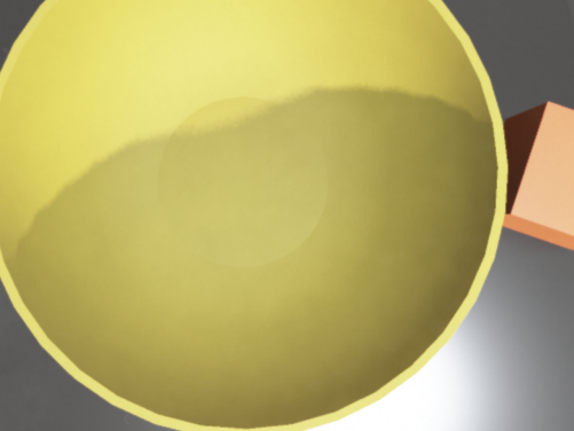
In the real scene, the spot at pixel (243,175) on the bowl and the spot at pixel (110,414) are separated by 10.8 cm, point to point.
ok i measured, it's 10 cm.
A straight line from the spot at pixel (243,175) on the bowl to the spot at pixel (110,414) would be 10 cm long.
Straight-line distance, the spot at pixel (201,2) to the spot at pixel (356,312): 11.8 cm.
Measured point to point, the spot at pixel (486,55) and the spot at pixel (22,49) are 16.7 cm apart.
